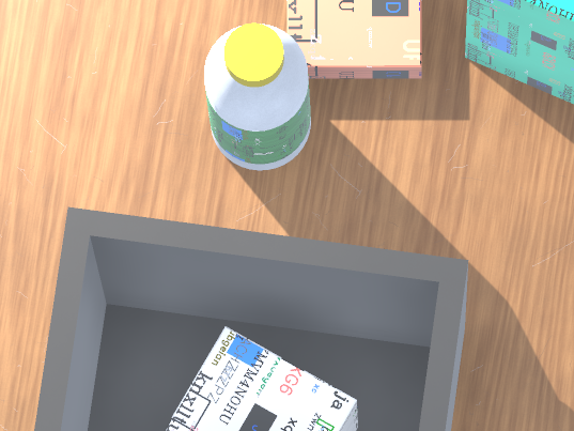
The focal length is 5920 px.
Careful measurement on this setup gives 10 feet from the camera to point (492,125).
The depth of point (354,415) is 10 feet.
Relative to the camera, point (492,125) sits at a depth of 10 feet.
